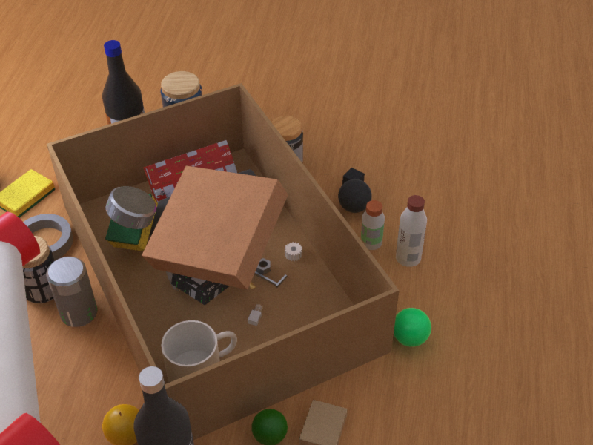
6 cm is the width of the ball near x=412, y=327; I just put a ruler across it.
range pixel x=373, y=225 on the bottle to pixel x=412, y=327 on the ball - 23 cm
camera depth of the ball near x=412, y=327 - 140 cm
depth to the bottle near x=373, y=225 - 155 cm
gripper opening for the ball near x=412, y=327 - 6 cm
